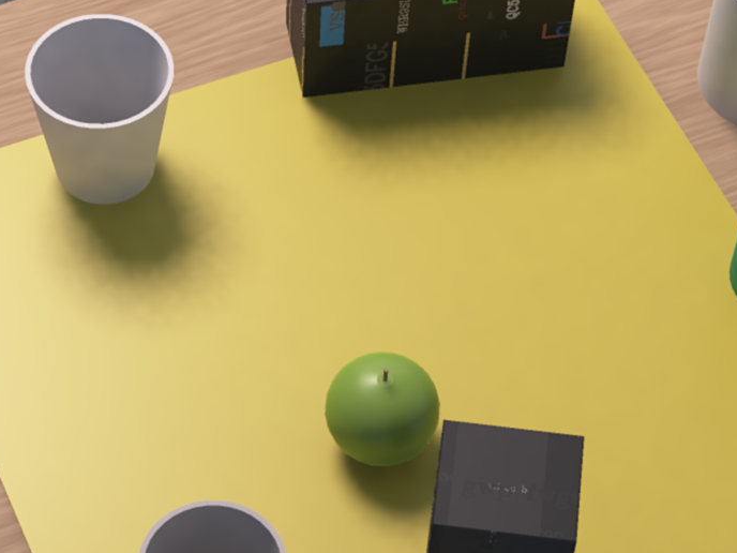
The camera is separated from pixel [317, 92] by 1.62 meters.
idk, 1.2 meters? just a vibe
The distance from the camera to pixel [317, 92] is 1.62 meters.
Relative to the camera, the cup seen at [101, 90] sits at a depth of 1.57 meters.
